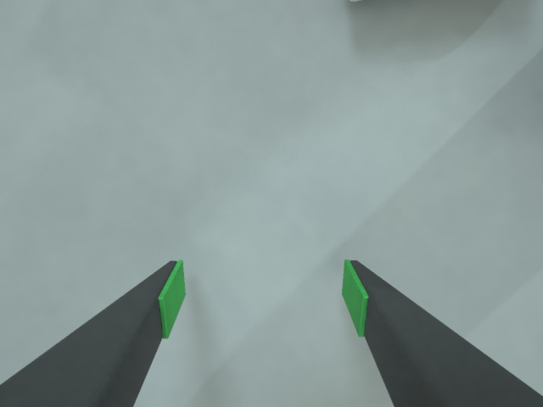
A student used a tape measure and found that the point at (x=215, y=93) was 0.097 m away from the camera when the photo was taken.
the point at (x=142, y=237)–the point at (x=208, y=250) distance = 0.023 m
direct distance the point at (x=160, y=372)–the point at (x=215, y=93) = 0.109 m
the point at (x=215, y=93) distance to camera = 0.097 m
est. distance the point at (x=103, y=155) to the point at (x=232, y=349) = 0.084 m
